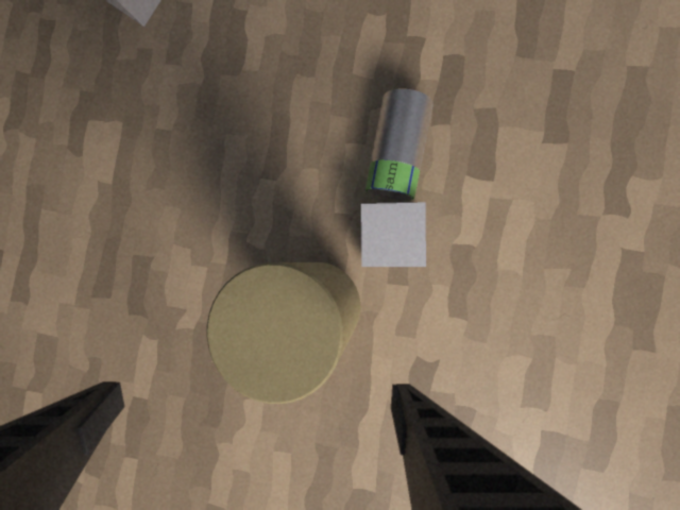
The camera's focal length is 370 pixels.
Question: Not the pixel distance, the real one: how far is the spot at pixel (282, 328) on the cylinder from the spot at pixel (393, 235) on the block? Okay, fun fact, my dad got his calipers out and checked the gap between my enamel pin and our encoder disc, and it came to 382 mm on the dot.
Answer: around 74 mm

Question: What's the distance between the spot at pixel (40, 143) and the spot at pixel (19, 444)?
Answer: around 232 mm

